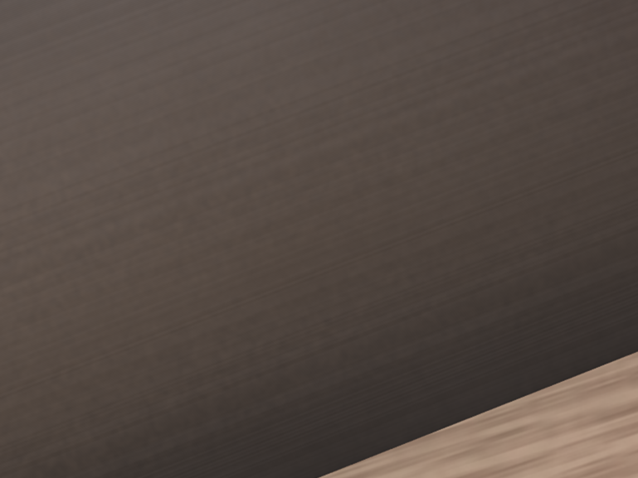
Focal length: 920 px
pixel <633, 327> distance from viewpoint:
0.258 meters
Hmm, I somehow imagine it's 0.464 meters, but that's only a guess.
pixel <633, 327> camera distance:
0.258 meters
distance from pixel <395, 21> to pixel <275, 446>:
0.121 meters
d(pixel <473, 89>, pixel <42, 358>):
0.115 meters
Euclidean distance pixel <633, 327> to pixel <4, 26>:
0.182 meters
